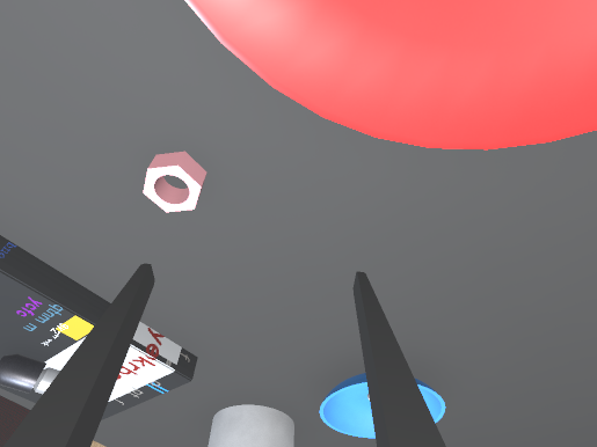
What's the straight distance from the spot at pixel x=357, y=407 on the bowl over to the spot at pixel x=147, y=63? 309 mm.
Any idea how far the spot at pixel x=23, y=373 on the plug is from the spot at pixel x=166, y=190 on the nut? 179 mm.
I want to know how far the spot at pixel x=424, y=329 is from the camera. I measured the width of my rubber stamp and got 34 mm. 269 mm.
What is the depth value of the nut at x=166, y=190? 190 mm.
